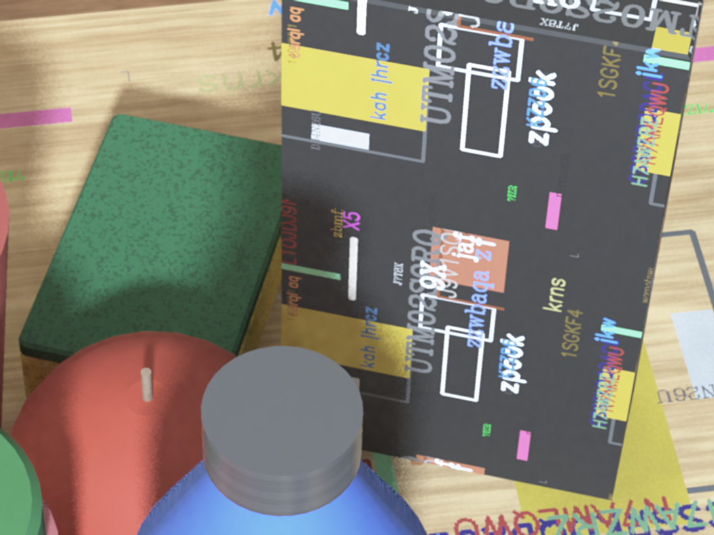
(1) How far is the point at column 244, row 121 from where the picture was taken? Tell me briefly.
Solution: Roughly 76.3 cm.
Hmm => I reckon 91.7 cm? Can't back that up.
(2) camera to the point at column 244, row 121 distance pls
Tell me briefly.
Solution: About 76.3 cm.
